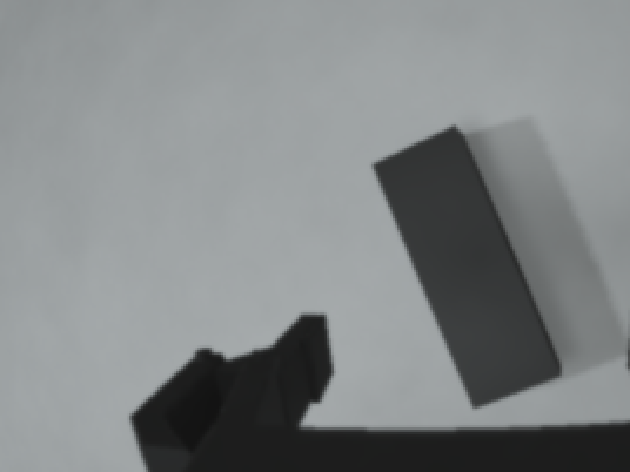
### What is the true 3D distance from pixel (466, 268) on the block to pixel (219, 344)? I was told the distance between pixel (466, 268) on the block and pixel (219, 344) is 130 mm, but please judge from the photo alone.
about 141 mm

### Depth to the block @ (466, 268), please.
about 215 mm

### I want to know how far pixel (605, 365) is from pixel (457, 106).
about 132 mm

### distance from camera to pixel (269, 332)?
about 277 mm

